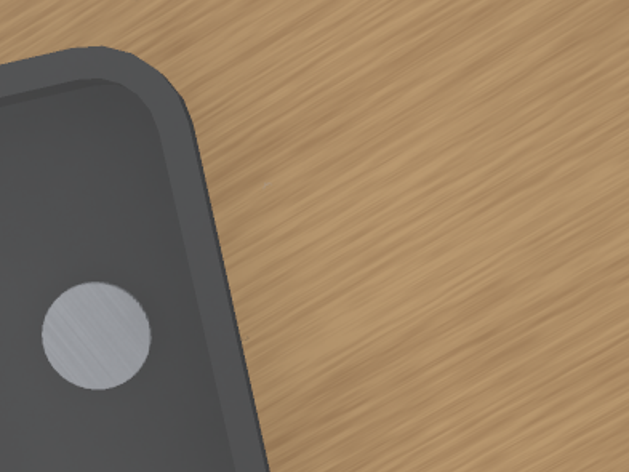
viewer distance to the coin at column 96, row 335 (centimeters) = 19
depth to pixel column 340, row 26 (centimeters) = 19
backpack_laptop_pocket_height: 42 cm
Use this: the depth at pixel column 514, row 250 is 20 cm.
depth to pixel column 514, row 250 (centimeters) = 20
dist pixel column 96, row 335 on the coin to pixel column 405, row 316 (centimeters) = 6
